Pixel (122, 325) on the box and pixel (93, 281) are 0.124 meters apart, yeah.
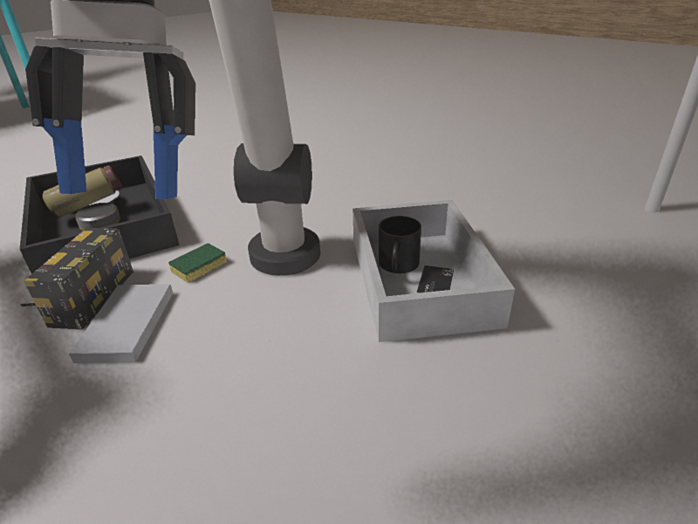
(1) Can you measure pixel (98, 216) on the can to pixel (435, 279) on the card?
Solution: Roughly 0.839 meters
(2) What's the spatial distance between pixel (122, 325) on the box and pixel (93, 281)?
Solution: 0.124 meters
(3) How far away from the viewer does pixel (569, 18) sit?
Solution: Roughly 3.451 meters
